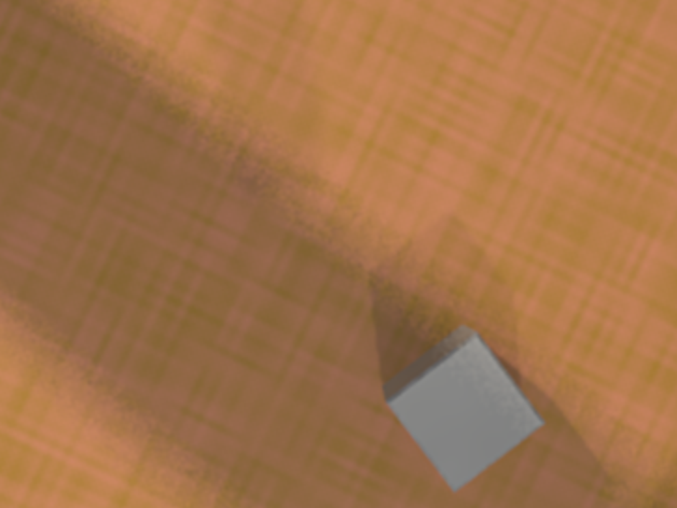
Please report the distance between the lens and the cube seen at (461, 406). About 7.5 in.
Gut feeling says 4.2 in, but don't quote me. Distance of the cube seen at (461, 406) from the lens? I'd estimate 7.5 in.
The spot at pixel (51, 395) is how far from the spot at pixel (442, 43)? Somewhere around 5.7 in.
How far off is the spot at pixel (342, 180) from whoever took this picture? 8.7 in, roughly.
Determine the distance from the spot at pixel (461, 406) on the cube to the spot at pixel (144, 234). Around 3.9 in, point to point.
